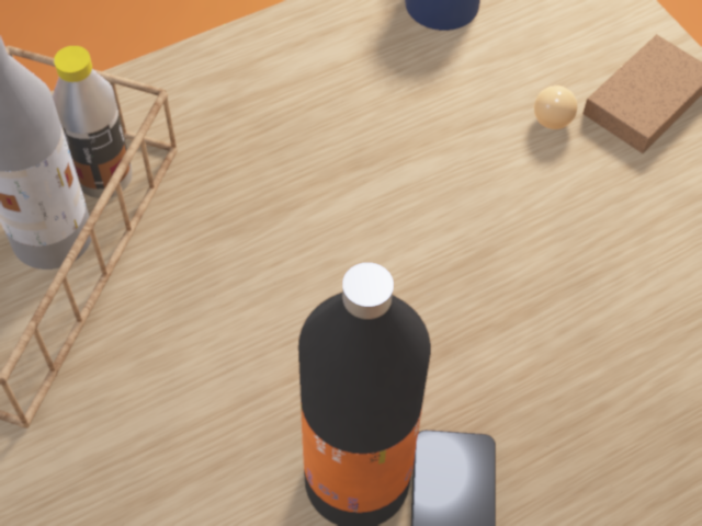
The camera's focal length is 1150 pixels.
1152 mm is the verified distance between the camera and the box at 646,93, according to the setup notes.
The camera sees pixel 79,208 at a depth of 1028 mm.
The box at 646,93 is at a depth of 1152 mm.
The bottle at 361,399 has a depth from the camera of 733 mm.
